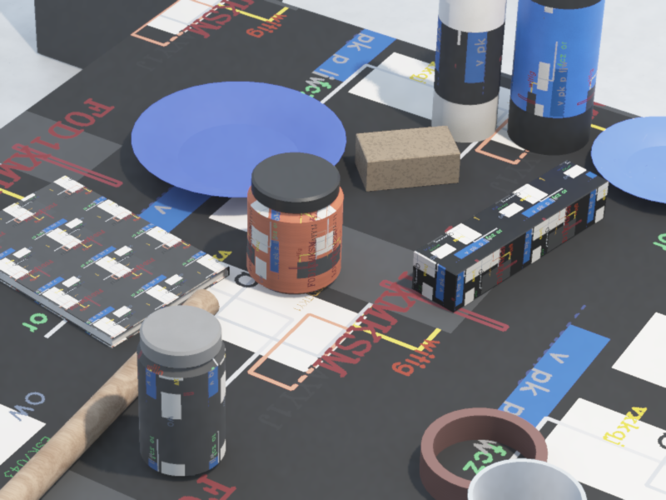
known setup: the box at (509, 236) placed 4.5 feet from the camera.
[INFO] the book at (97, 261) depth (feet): 4.5
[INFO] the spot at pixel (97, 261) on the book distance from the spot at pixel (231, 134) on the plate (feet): 0.6
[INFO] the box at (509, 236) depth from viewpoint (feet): 4.5
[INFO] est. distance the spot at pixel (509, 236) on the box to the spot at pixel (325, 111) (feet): 0.7
